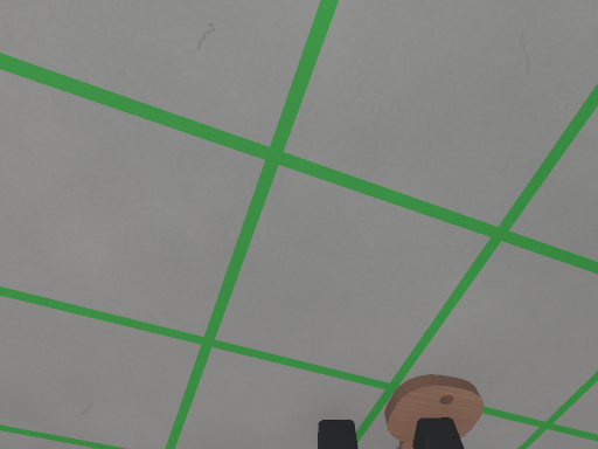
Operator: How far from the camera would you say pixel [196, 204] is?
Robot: 85 mm
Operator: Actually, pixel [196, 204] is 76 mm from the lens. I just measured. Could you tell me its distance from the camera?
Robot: 76 mm
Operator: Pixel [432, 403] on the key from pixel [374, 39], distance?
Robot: 86 mm
